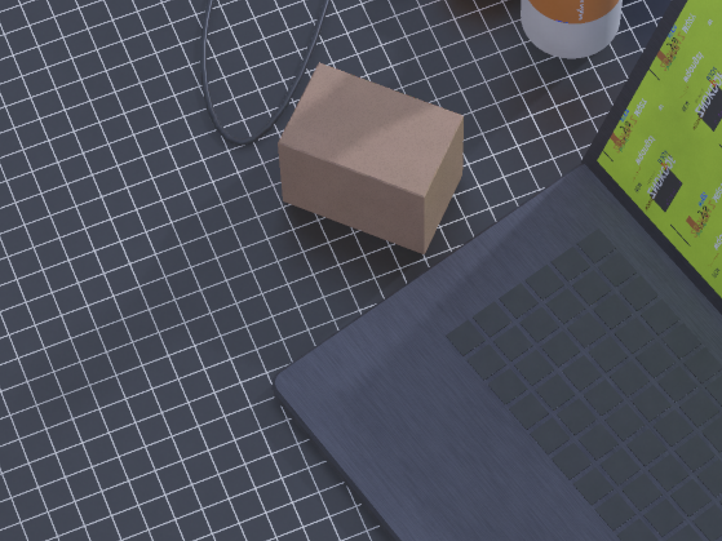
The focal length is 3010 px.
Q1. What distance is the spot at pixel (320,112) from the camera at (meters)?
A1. 1.69 m.

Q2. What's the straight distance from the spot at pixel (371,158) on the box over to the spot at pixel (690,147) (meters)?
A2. 0.18 m.

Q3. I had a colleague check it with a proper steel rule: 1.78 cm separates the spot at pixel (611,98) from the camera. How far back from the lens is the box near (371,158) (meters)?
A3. 1.68 m.

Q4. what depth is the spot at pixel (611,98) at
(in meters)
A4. About 1.78 m, going by the photo. Is 1.78 cm a typo?

